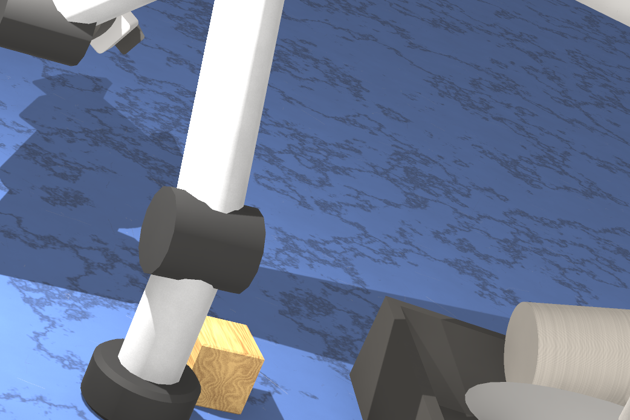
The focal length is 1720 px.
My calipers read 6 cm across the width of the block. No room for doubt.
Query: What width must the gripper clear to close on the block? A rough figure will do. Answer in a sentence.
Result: The physical width of the block comes out to 6 cm.
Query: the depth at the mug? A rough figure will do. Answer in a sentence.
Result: The distance from the camera to the mug is 148 cm.
